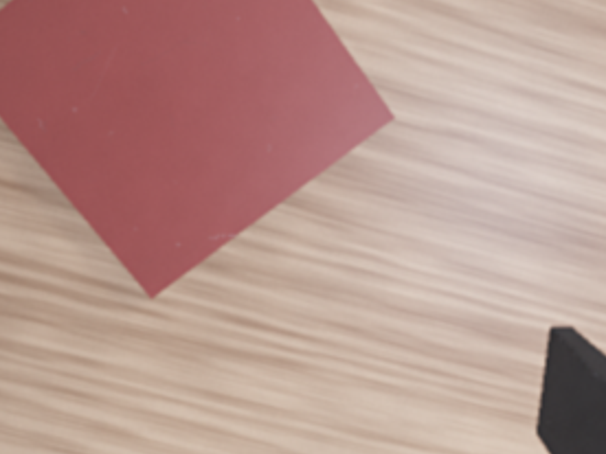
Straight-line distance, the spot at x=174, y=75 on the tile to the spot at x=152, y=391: 11.1 centimetres.
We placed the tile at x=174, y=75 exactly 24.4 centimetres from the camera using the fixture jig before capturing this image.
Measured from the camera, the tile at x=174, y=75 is 24.4 centimetres away.
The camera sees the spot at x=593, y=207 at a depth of 26.6 centimetres.
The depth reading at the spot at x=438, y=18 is 25 centimetres.
